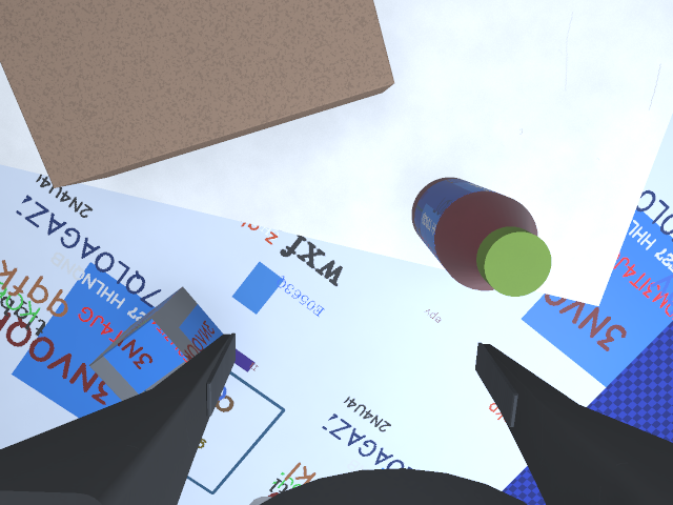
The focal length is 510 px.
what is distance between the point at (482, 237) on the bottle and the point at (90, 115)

about 21.9 centimetres

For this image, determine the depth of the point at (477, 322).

about 38.7 centimetres

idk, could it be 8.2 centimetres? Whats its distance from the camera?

about 38.7 centimetres

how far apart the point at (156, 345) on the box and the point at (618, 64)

about 35.7 centimetres

